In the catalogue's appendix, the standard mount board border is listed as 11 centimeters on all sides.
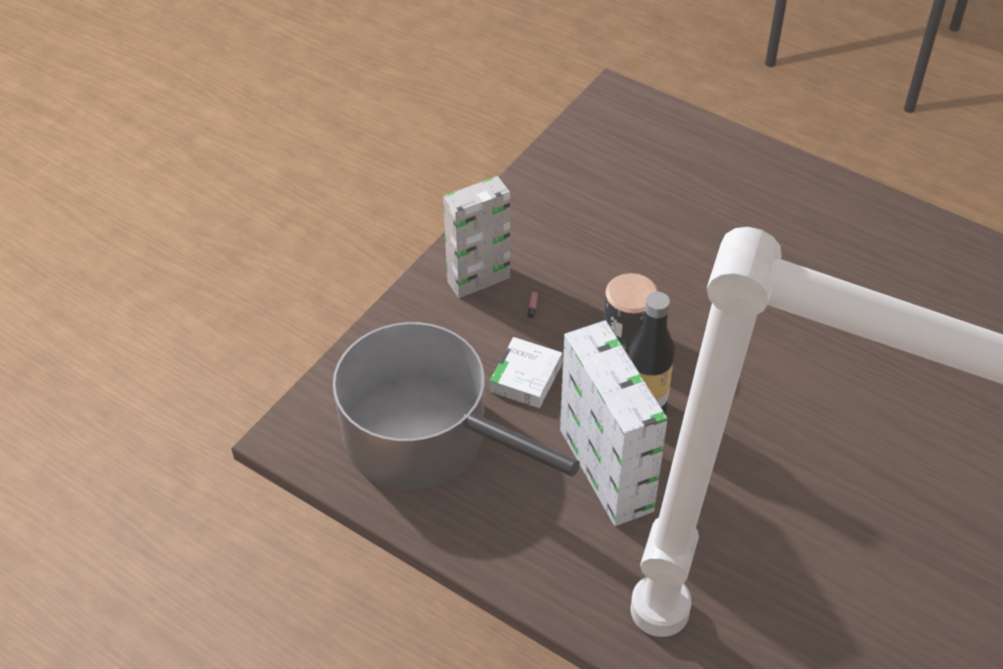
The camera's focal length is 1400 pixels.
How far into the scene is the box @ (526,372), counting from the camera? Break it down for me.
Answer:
Physical span ≈ 8.0 cm
Endpoints: (499, 363), (552, 381)
Span in pixels = sqrt((552 - 499)^2 + (381 - 363)^2) = 56 px
Distance = focal length * physical span / span in pixels = 1400 * 8.0 / 56 = 200.0 cm
